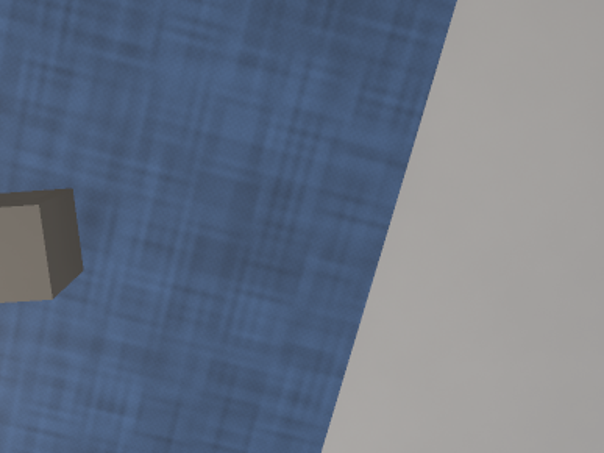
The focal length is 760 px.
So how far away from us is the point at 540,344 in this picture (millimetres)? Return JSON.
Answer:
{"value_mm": 336}
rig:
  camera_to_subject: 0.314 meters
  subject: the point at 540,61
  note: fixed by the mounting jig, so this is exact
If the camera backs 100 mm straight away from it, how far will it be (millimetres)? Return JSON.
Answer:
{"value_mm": 414}
